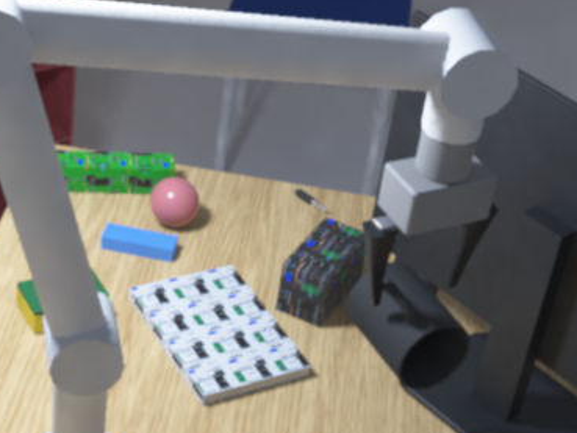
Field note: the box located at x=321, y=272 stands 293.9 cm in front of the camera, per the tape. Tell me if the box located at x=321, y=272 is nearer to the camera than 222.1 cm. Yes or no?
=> no
